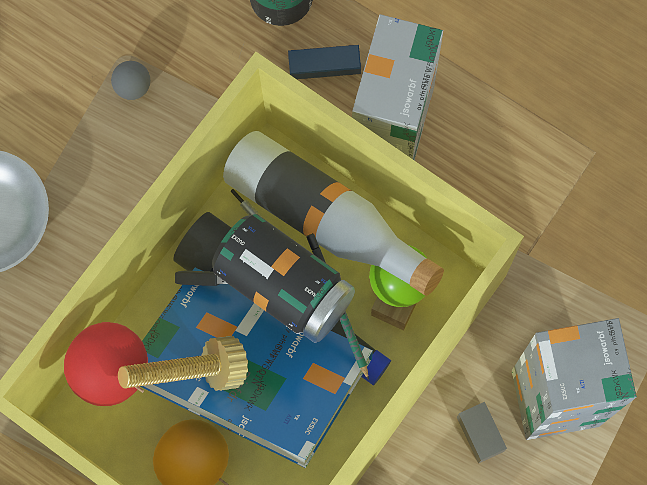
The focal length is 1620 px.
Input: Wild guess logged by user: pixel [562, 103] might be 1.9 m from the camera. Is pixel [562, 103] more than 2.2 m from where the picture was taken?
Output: yes
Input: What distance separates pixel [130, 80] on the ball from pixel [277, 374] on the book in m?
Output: About 0.4 m apart.
